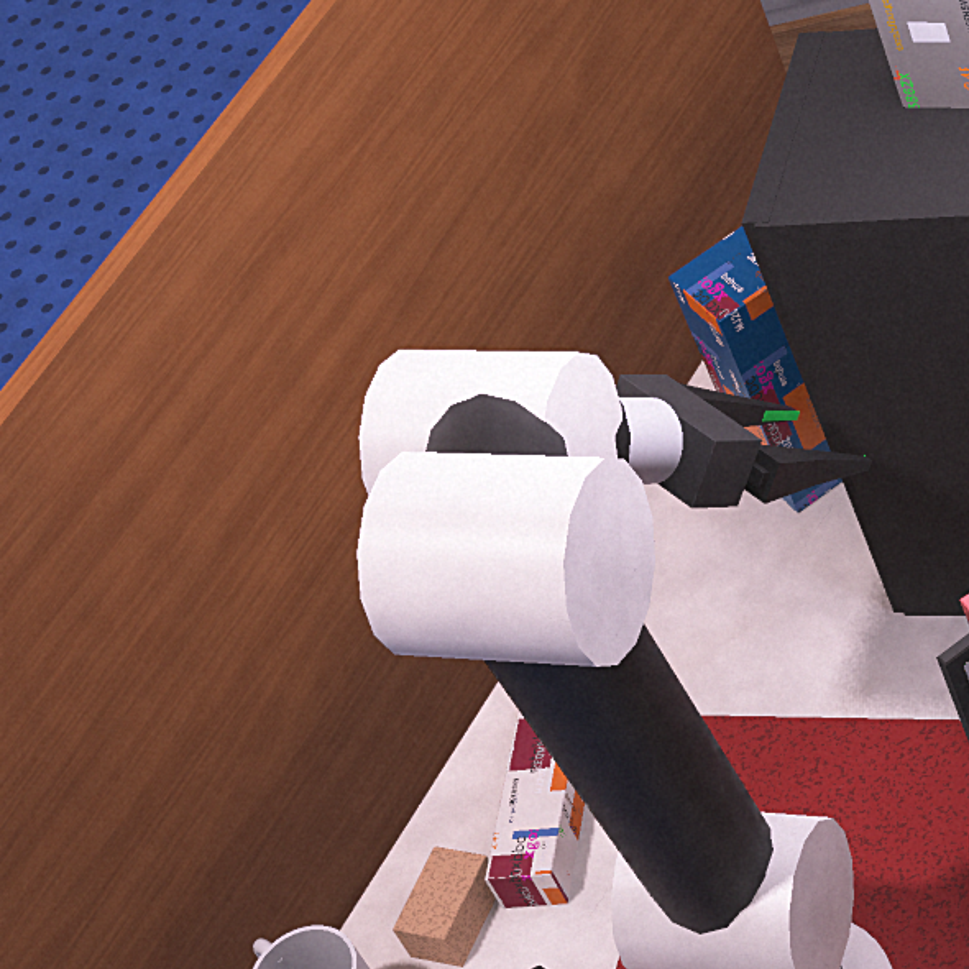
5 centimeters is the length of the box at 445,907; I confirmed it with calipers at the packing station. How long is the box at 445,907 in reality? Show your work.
True span = 5.0 cm (as stated)
Answer: 5.0 cm
